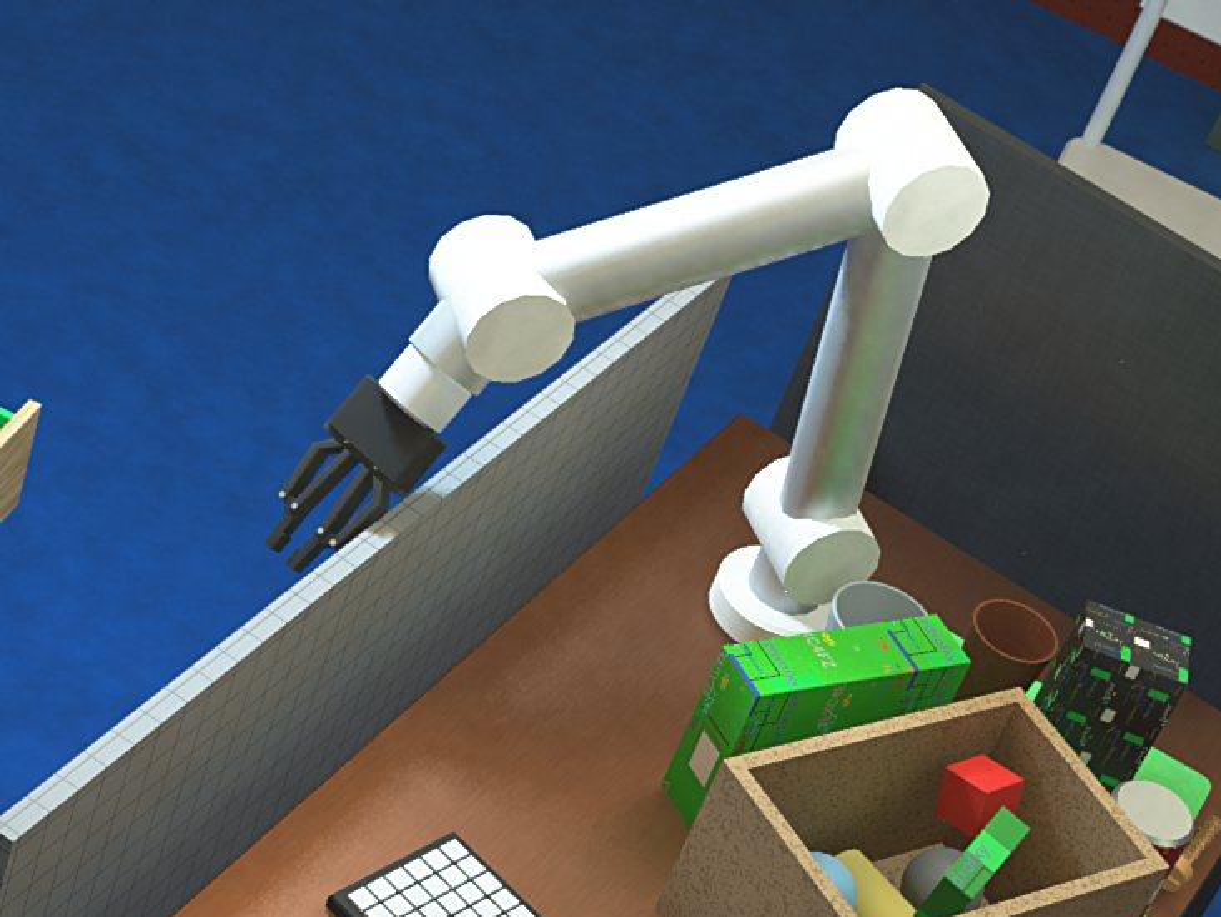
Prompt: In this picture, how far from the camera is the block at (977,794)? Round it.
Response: ~2.4 m

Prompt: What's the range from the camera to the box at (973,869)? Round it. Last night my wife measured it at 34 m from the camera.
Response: It looks closer to 2.3 m, so I'd double-check that 34 m.

